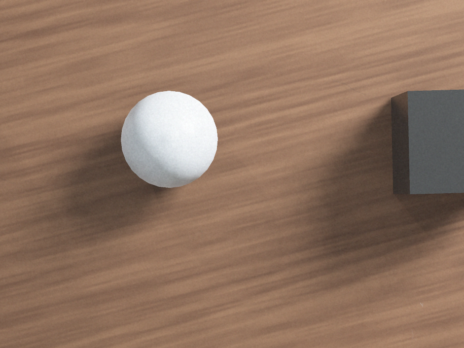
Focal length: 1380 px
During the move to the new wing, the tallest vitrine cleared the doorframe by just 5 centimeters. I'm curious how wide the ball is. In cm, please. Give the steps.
Depth ≈ 56.1 cm
Opposite edges: (135, 105), (203, 173)
Span in the image = √((203 - 135)² + (173 - 105)²) = 96 px
True span = depth · span in the image / focal length = 56.1 · 96 / 1380 = 3.9 cm
